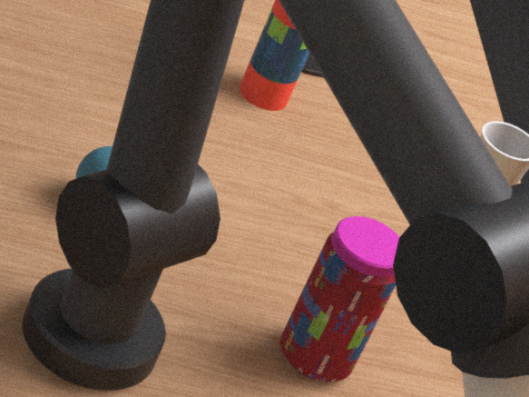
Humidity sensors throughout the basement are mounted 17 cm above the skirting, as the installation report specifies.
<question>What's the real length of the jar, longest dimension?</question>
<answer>roughly 17 cm</answer>
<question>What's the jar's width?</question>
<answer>roughly 7 cm</answer>
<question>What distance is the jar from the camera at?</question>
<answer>roughly 172 cm</answer>
